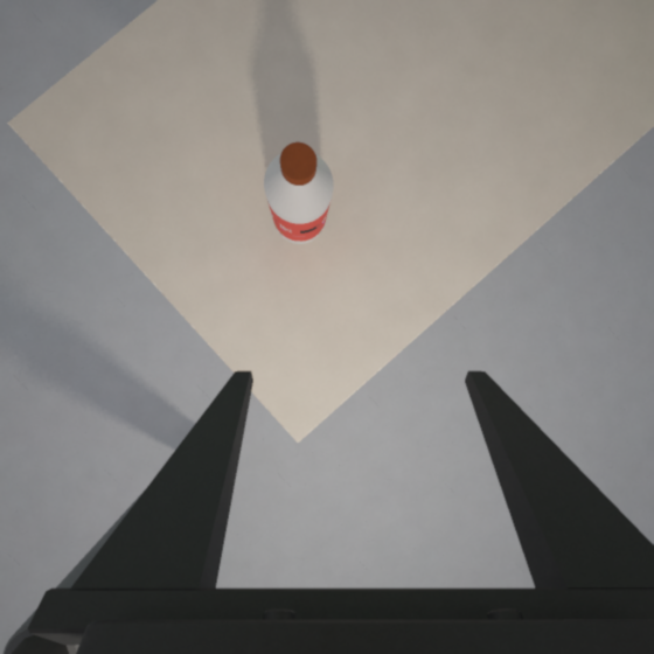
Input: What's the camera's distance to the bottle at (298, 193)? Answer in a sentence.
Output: I'd say 30.7 cm.
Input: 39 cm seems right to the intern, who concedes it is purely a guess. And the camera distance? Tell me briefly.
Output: 30.7 cm or so.
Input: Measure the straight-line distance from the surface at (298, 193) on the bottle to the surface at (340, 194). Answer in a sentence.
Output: I'd say 15.5 cm.
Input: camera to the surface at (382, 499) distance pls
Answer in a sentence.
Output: It's 114.3 cm away.
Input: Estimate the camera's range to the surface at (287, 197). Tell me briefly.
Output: Close to 31.4 cm.
